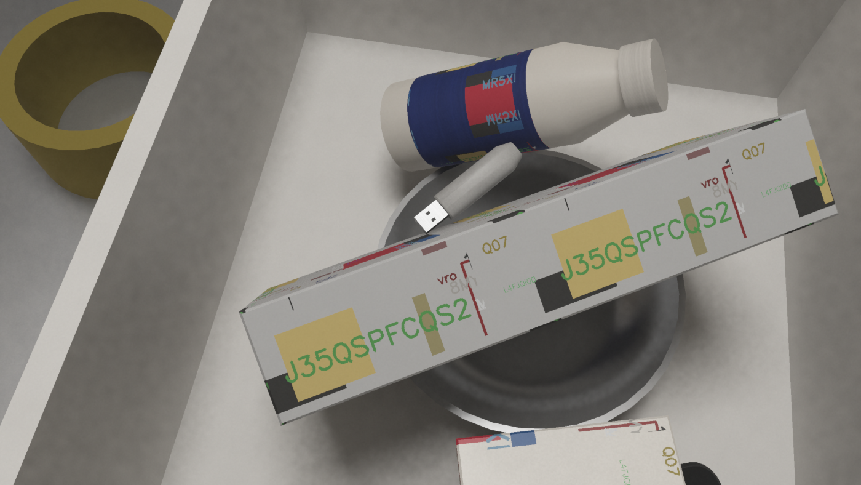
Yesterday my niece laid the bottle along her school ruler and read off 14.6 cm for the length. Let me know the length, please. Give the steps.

Actual span ≈ 14.6 cm (your figure)
Answer: 14.6 cm
